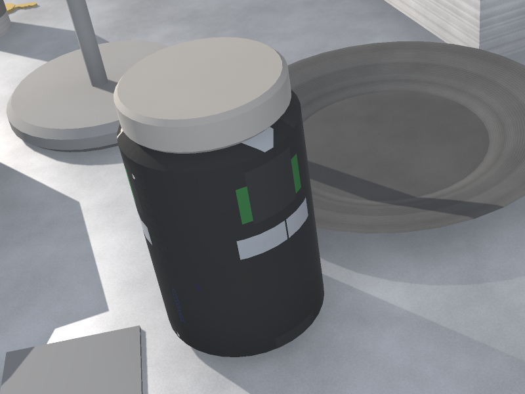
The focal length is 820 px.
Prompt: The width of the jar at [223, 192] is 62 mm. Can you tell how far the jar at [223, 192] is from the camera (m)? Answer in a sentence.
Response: The camera is separated from the jar at [223, 192] by 0.264 m.

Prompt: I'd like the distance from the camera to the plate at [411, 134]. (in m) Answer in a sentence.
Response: The plate at [411, 134] sits 0.418 m from the camera.

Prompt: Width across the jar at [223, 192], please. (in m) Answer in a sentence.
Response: Measured across, the jar at [223, 192] comes to 0.062 m.

